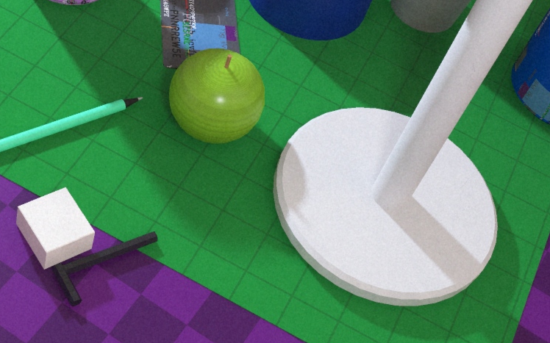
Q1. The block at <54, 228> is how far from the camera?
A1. 586 mm

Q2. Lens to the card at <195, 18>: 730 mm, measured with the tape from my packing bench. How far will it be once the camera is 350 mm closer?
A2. 380 mm

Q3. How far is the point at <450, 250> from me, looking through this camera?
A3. 649 mm

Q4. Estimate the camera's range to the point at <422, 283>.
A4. 630 mm

